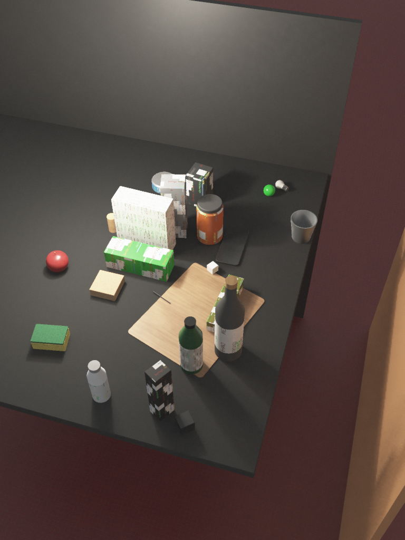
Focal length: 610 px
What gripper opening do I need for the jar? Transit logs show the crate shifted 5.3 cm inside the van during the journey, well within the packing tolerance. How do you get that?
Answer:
Distance from the camera ≈ 189.5 cm
Endpoints: (196, 219), (222, 219)
Span in pixels = 222 − 196 = 26 px
True span = distance from the camera × span in pixels / focal length = 189.5 × 26 / 610 = 8.1 cm
